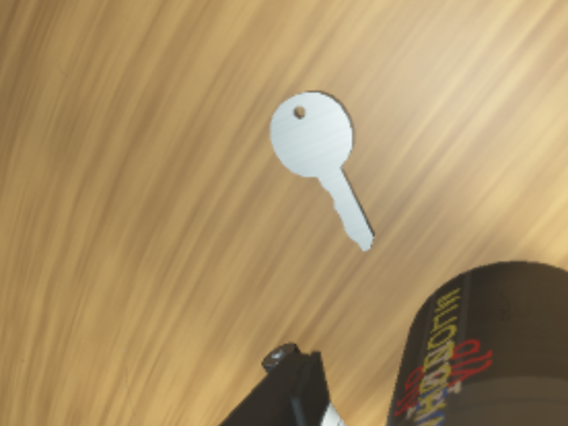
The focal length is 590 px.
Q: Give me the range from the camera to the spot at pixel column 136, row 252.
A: 21.7 centimeters
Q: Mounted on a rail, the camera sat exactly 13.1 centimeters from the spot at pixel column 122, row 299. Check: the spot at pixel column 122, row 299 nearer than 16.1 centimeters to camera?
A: Yep
